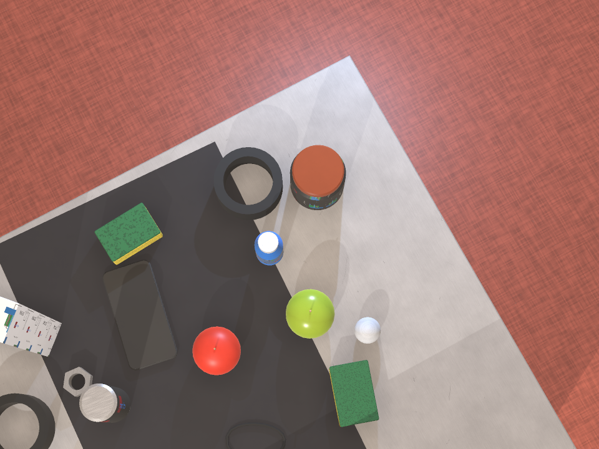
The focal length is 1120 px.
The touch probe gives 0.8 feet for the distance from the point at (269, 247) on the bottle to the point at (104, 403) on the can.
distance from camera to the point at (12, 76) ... 6.4 feet.
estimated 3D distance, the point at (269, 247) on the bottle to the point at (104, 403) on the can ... 0.8 feet.
